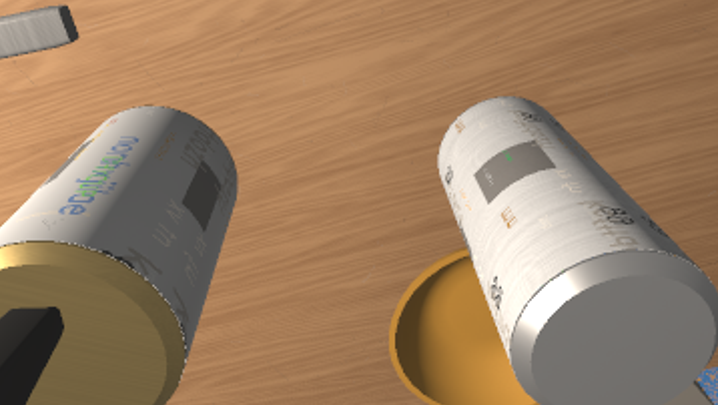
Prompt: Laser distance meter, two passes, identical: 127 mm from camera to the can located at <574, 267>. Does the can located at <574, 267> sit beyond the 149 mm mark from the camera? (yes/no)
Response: no

